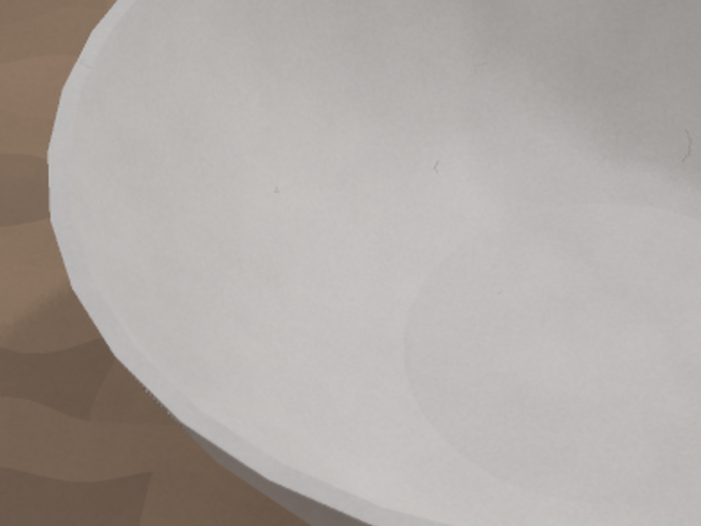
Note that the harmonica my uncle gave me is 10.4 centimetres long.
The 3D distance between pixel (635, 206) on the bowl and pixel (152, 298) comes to 10.4 centimetres.
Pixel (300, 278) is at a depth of 30.5 centimetres.
